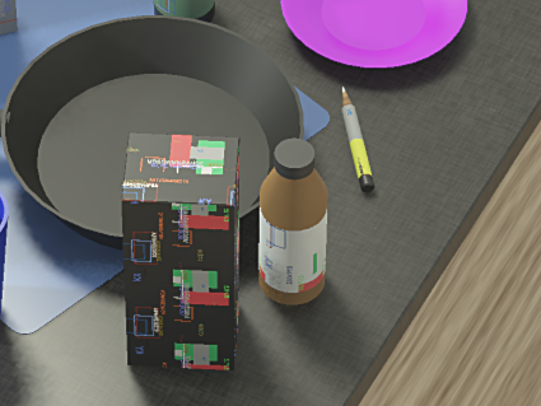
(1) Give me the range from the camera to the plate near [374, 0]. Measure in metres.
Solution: 2.74
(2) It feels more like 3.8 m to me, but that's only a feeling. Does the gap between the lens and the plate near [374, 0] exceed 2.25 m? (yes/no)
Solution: Yes
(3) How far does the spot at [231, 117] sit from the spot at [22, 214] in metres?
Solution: 0.19
